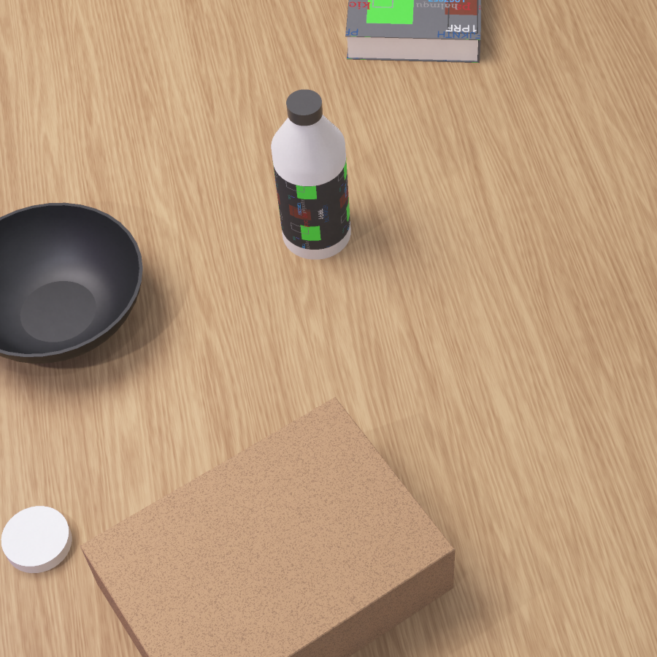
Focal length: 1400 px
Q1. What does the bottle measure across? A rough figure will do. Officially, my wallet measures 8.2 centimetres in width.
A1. Close to 6 centimetres.

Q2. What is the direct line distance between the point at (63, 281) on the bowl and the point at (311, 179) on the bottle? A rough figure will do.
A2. Approximately 26 centimetres.

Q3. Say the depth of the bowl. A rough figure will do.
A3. Roughly 128 centimetres from the viewpoint.

